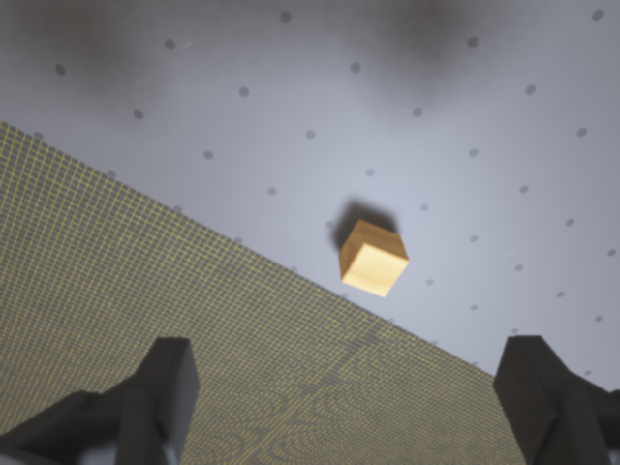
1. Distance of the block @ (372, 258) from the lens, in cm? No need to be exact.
21 centimeters
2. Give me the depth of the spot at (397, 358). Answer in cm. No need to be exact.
117 centimeters
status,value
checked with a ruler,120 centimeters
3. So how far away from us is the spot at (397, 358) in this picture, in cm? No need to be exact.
120 centimeters
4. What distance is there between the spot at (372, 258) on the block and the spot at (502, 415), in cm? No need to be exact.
138 centimeters
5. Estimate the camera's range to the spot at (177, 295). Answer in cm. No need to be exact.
108 centimeters
